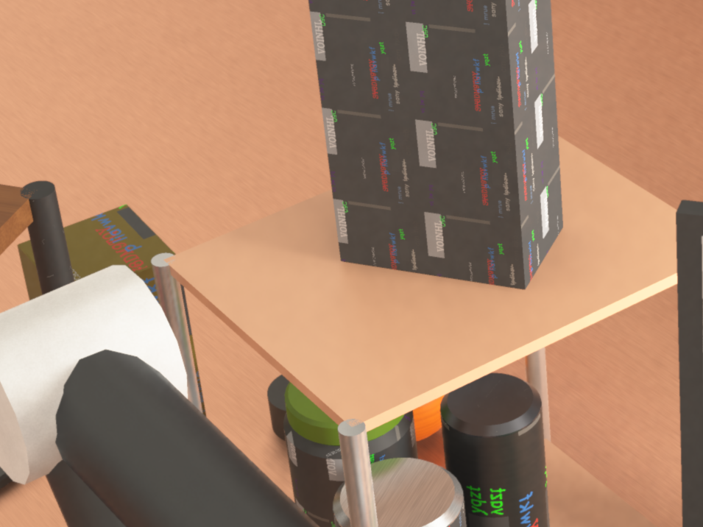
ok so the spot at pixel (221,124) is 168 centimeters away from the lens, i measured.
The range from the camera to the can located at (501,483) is 112 centimeters.
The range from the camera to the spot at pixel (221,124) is 168 centimeters.
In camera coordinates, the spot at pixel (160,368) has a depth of 84 centimeters.
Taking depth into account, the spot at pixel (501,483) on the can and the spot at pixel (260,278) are 17 centimeters apart.
